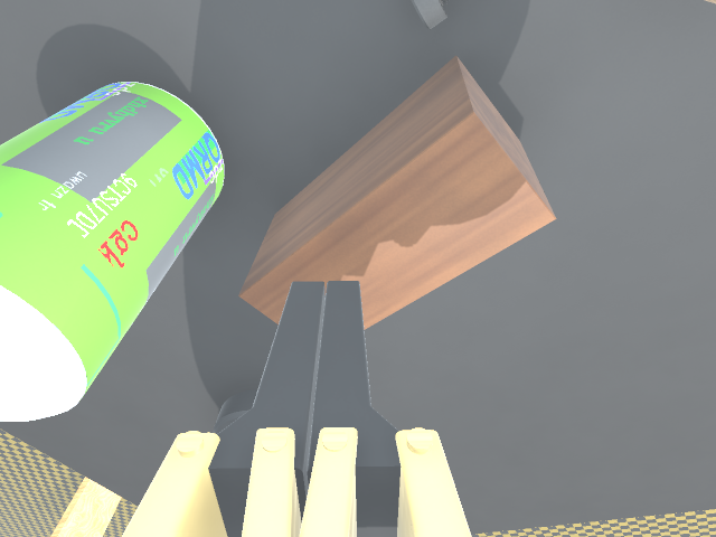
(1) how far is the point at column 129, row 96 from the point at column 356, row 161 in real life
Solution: As the crow flies, the point at column 356, row 161 to the point at column 129, row 96 is 91 millimetres.
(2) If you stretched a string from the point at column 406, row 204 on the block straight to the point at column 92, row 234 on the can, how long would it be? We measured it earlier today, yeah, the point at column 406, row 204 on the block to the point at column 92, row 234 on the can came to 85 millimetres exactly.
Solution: The vector from the point at column 406, row 204 on the block to the point at column 92, row 234 on the can has a length of 85 millimetres.
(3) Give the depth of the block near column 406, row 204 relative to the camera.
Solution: The range from the camera to the block near column 406, row 204 is 128 millimetres.
